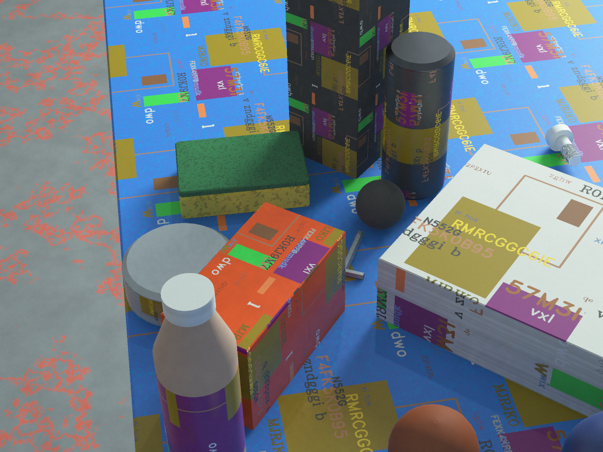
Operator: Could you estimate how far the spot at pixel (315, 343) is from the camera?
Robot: roughly 30.6 inches
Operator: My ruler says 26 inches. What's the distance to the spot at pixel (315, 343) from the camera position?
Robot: 26 inches
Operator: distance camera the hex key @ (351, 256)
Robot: roughly 28.3 inches
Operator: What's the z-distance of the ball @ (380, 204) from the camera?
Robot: roughly 28.4 inches
